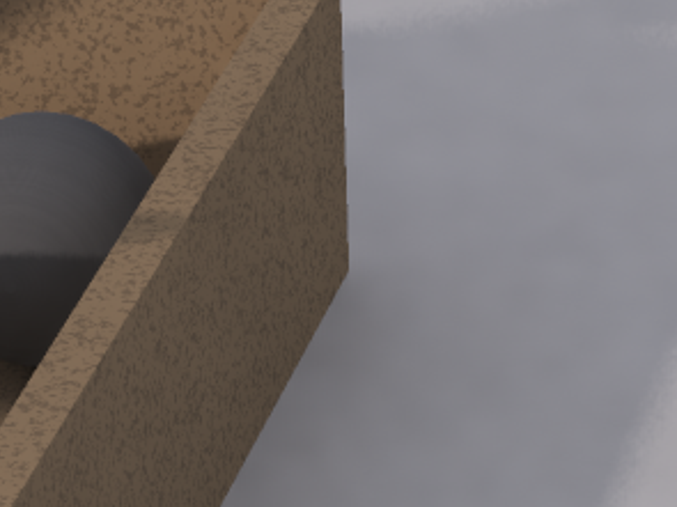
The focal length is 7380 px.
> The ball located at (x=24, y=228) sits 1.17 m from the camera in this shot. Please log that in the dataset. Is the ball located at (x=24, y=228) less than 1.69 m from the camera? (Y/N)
Y
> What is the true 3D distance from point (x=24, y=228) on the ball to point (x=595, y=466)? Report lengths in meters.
0.1 m
